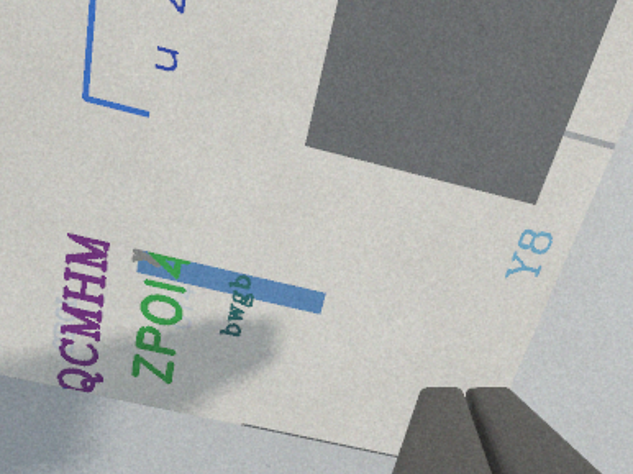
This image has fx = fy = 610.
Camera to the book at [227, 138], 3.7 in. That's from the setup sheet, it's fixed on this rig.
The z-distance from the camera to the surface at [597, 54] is 3.4 in.
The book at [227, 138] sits 3.7 in from the camera.
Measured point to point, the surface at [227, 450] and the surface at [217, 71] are 3.4 in apart.
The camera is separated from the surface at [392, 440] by 4.4 in.
